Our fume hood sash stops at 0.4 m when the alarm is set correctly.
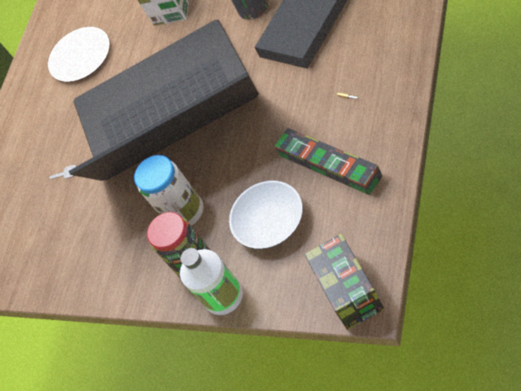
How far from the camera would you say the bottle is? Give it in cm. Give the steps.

Actual span: about 6.7 cm
Endpoints: (193, 293), (225, 266)
Span in pixels = sqrt((225 - 193)^2 + (293 - 266)^2) = 42 px
Focal length: about 920 px
Depth = focal length * actual span / span in pixels = 920 * 6.7 / 42 = 146.8 cm
